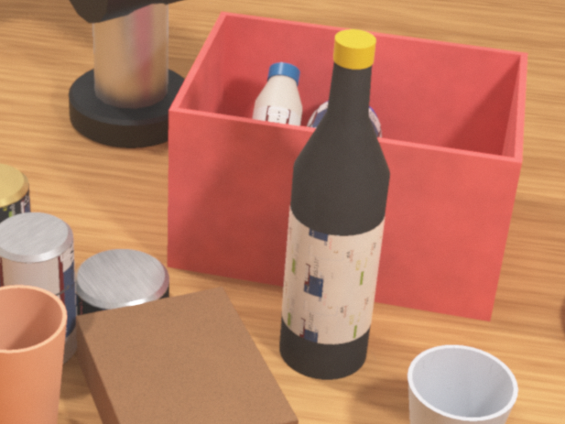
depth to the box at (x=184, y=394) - 95.3 centimetres.
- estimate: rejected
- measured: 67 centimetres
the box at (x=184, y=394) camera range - 67 centimetres.
